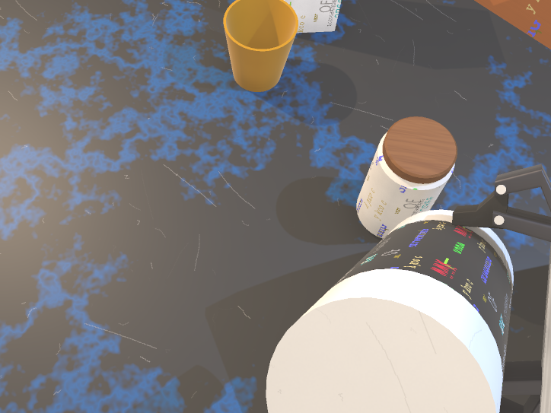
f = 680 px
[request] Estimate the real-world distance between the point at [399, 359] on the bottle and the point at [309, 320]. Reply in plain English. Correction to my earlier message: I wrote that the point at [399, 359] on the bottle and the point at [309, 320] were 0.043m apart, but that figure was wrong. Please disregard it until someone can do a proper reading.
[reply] The vector from the point at [399, 359] on the bottle to the point at [309, 320] has a length of 0.032m.
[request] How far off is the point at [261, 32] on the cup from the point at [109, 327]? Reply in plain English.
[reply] Between the point at [261, 32] on the cup and the point at [109, 327], the distance is 0.405m.
